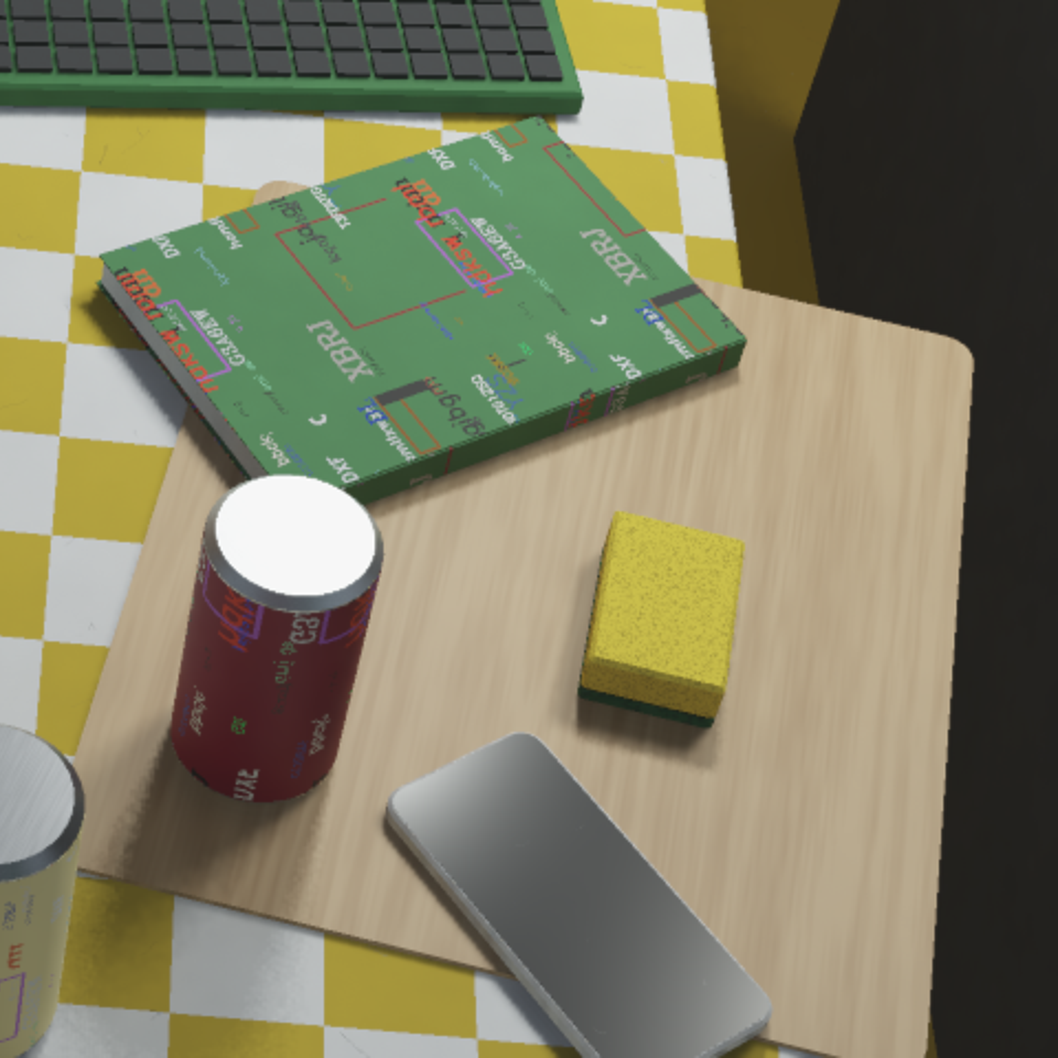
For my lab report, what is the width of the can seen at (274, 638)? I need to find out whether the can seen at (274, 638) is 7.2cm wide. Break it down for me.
Depth ~ 112.2 cm
Endpoints: (187, 622), (360, 656)
Apparent span = sqrt((360 - 187)**2 + (656 - 622)**2) = 176 px
Focal length ~ 3060 px
Physical span = depth * apparent span / focal length = 112.2 * 176 / 3060 = 6.5 cm
